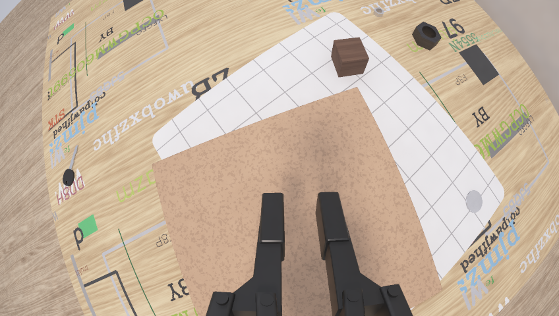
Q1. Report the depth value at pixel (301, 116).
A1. Estimated at 22.4 cm.

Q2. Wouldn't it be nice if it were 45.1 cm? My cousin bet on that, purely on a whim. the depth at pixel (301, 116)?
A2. Roughly 22.4 cm.

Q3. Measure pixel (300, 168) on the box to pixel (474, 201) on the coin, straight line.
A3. They're about 19.9 cm apart.

